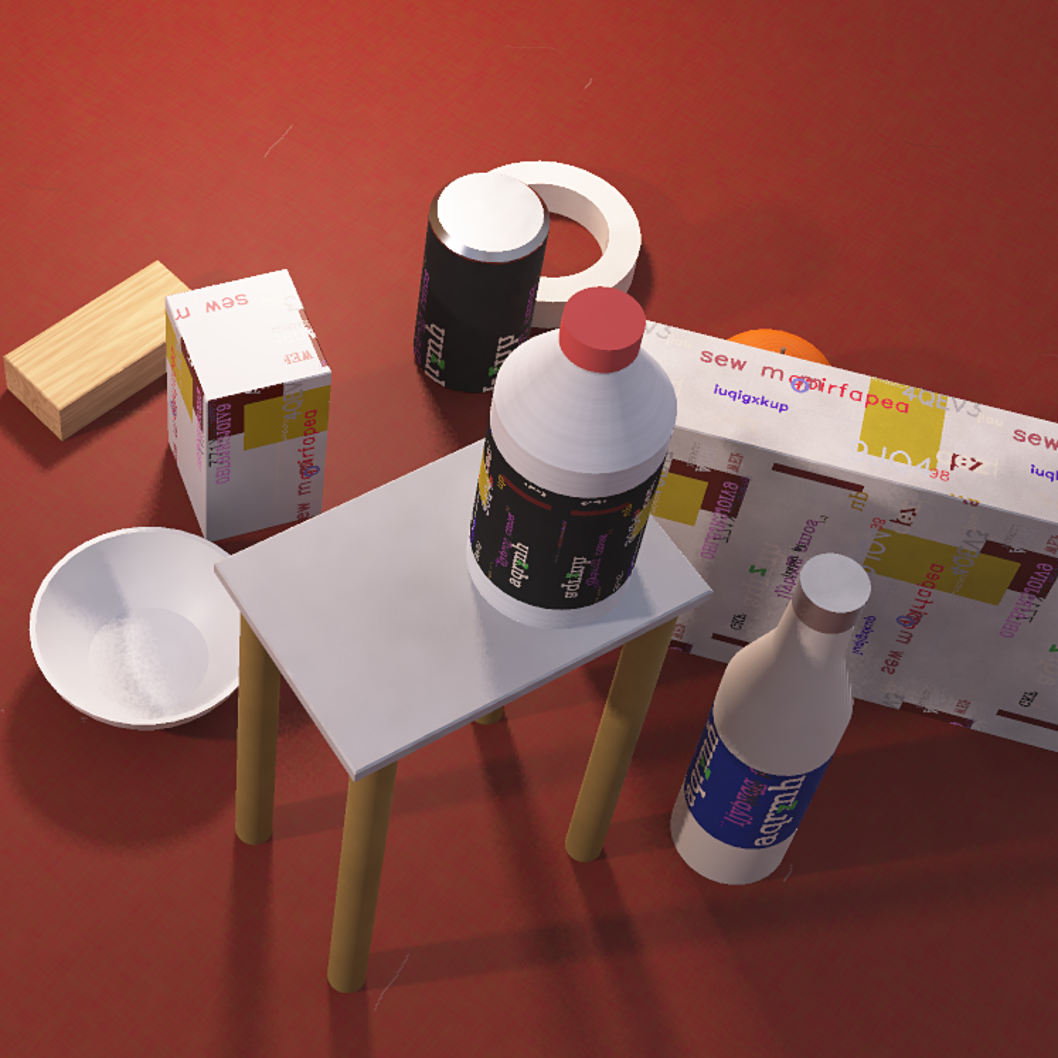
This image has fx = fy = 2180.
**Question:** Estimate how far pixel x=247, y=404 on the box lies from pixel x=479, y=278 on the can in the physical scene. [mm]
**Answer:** Roughly 160 mm

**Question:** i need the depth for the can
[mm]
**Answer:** Roughly 1178 mm

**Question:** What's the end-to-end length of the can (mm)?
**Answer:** Roughly 132 mm

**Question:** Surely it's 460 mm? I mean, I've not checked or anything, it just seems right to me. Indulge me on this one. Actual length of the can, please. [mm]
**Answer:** Roughly 132 mm

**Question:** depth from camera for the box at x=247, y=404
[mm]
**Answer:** Roughly 1104 mm

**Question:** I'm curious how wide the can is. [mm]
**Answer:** Roughly 63 mm

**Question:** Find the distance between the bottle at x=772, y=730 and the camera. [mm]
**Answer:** Roughly 975 mm

